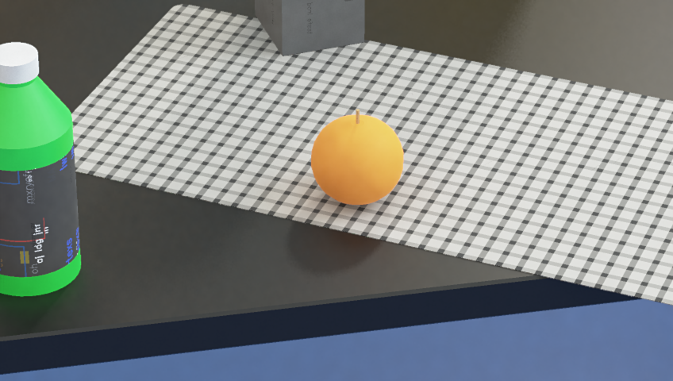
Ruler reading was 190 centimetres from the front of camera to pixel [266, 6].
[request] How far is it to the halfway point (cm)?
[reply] It works out to 95 centimetres.
